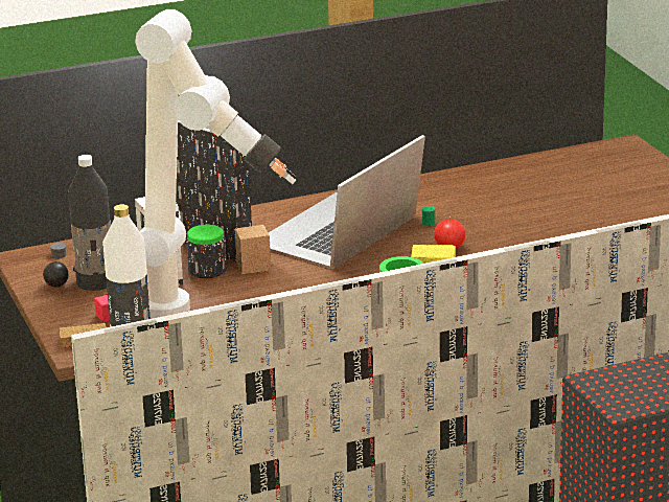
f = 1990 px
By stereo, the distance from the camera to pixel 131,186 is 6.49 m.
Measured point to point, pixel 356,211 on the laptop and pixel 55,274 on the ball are 0.91 m apart.
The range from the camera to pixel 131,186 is 6.49 m.
